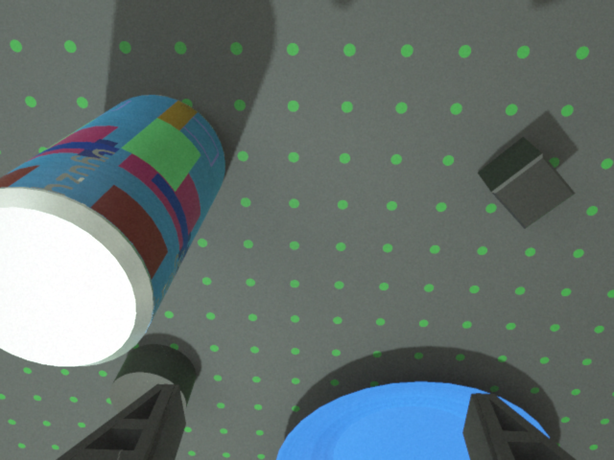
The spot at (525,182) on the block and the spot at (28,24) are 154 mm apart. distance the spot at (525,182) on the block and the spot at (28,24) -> It comes to 154 mm.
